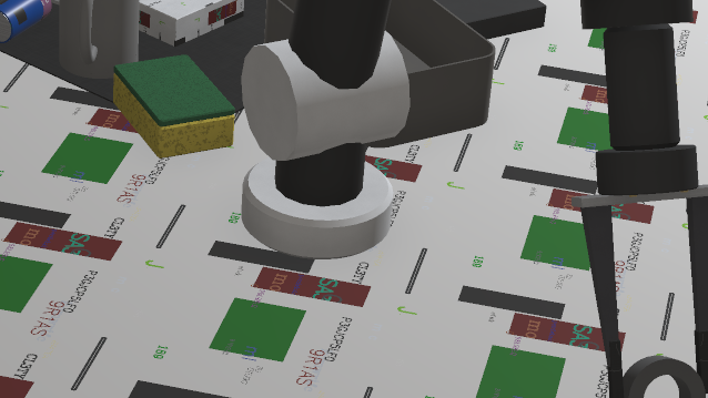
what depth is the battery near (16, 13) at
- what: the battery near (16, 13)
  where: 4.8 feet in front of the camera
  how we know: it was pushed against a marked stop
4.8 feet.
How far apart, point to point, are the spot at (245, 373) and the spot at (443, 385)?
0.3 feet.
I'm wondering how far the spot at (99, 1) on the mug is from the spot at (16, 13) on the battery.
0.3 feet.
